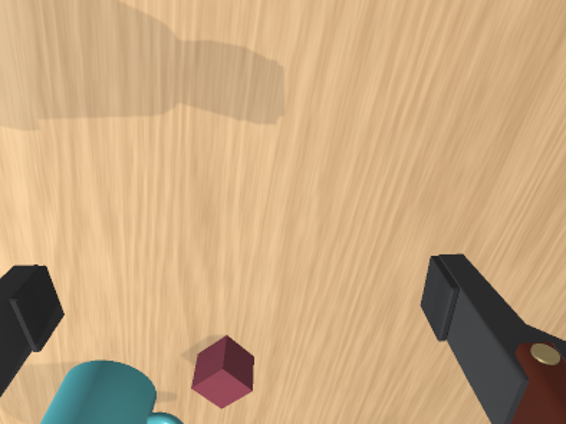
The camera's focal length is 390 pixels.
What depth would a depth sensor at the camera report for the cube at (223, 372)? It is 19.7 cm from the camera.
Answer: 19.7 cm
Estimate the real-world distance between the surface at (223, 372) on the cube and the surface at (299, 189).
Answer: about 10.2 cm
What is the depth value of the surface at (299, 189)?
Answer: about 17.5 cm
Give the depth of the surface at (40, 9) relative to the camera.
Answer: about 13.8 cm
